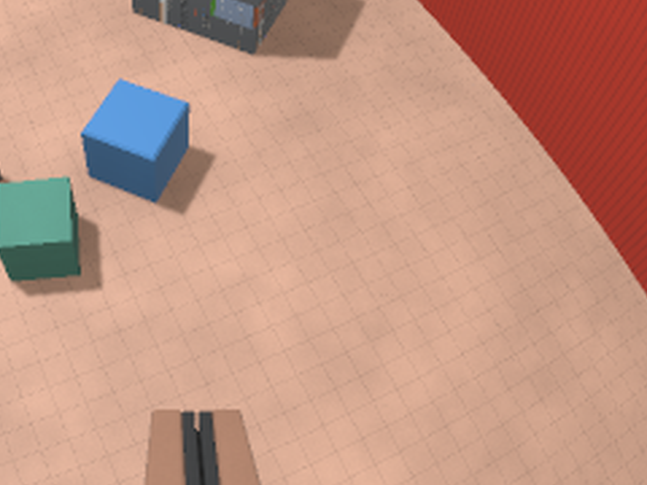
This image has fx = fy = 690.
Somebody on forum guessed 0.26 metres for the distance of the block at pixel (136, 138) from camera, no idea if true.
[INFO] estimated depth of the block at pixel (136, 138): 0.3 metres.
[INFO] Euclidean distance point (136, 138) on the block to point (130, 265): 0.06 metres.
